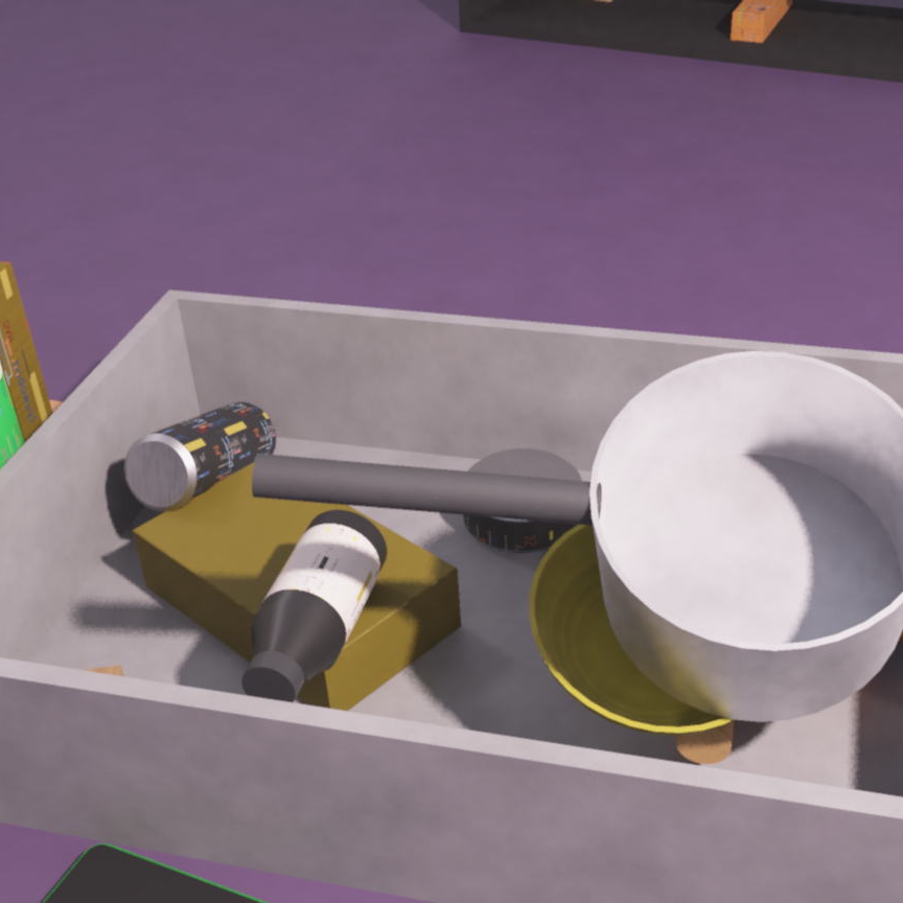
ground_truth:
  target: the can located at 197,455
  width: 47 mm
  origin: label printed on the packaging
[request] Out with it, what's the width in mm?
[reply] It's 47 mm.
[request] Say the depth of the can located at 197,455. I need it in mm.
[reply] Depth: 858 mm.
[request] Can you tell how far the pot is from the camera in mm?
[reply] The camera is 728 mm from the pot.
